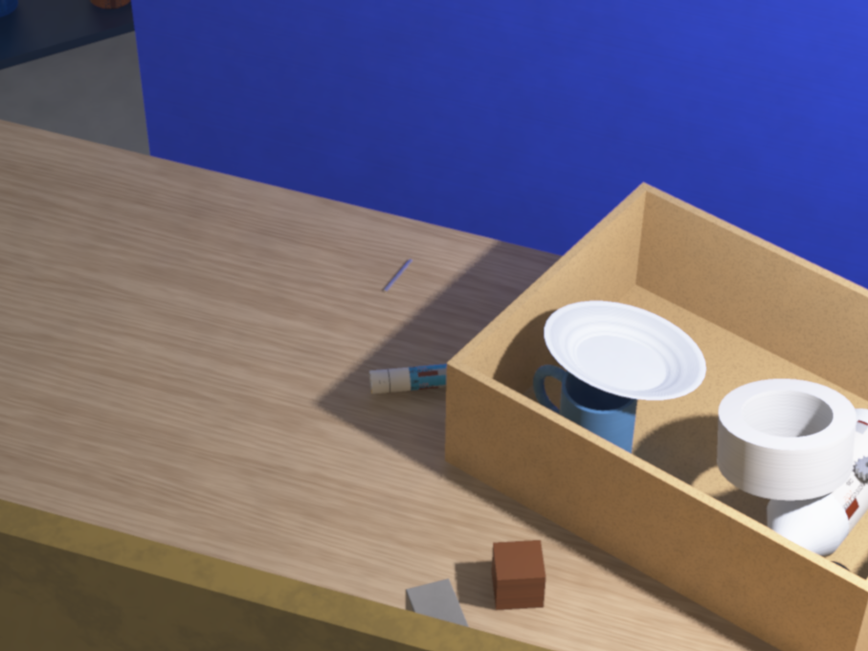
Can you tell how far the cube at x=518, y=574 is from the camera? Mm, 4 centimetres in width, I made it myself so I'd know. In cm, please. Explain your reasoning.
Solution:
Physical size ≈ 4.0 cm (given)
Opposite edges: (492, 576), (545, 573)
Apparent size = √((545 − 492)² + (576 − 573)²) = 53 px
Focal length ≈ 1940 px
Distance = focal length × physical size / apparent size = 1940 × 4.0 / 53 = 146.4 cm
